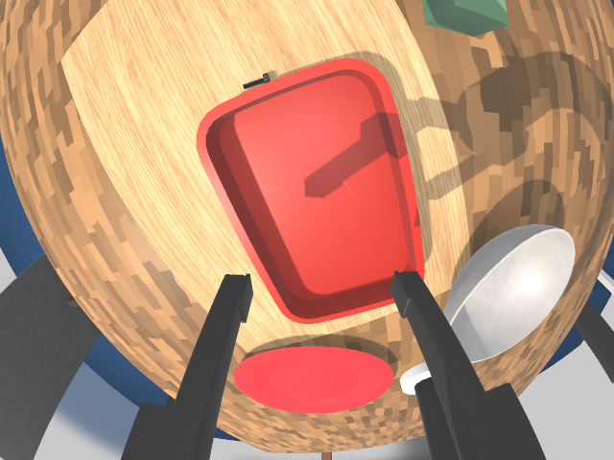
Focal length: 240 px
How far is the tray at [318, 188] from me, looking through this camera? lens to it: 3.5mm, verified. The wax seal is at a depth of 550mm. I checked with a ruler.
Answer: I think there's been a mix-up: it looks like 185mm, not 3.5mm.
